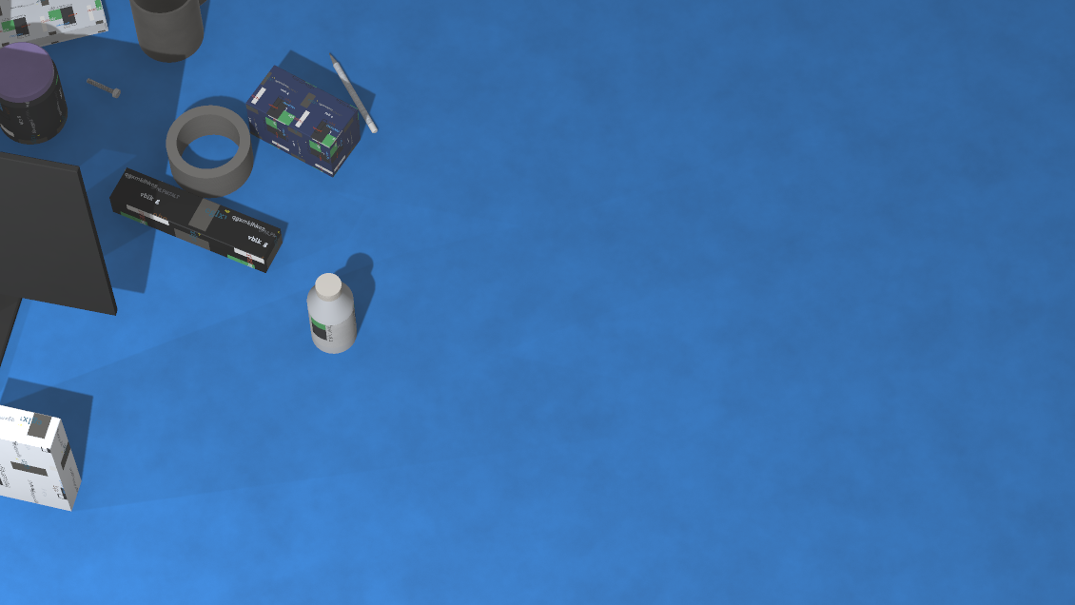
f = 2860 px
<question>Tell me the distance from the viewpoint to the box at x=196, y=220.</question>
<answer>about 3.39 meters</answer>
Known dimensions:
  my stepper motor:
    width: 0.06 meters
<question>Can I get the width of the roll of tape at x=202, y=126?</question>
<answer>about 0.1 meters</answer>
